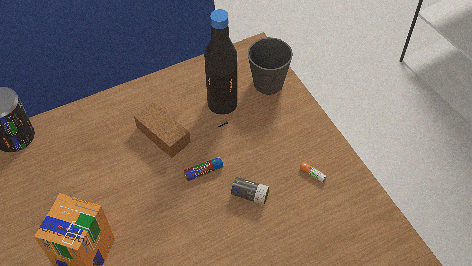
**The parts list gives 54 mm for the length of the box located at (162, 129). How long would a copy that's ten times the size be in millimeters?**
540 mm

